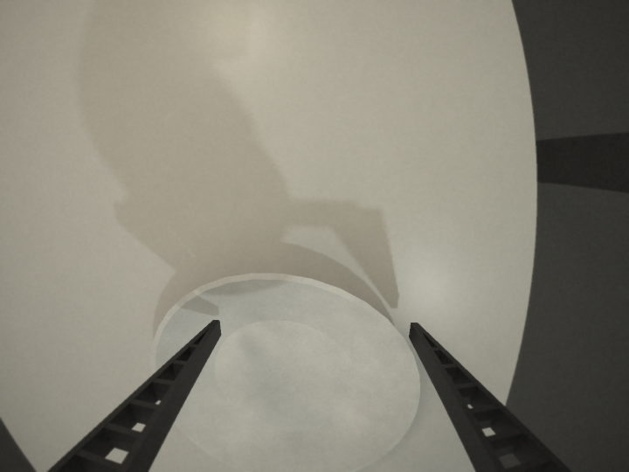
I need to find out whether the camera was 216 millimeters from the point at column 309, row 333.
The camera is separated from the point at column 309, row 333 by 166 millimeters.
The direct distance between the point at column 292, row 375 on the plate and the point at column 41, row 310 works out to 214 millimeters.
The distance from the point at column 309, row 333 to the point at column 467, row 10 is 201 millimeters.
